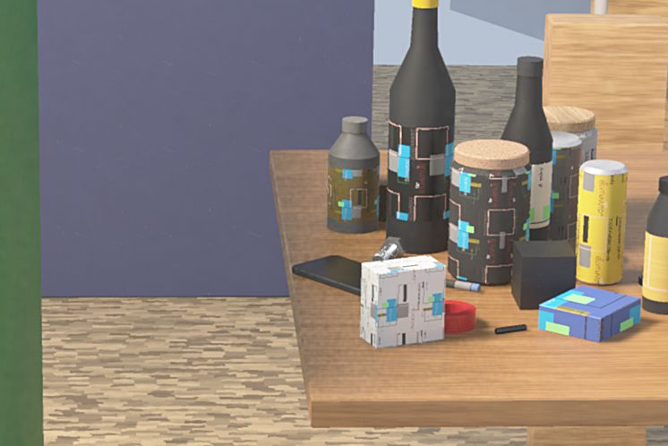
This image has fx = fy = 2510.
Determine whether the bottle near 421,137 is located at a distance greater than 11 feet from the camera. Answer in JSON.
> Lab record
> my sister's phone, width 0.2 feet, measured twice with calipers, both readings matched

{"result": false}

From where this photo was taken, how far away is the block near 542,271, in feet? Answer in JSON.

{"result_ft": 8.8}

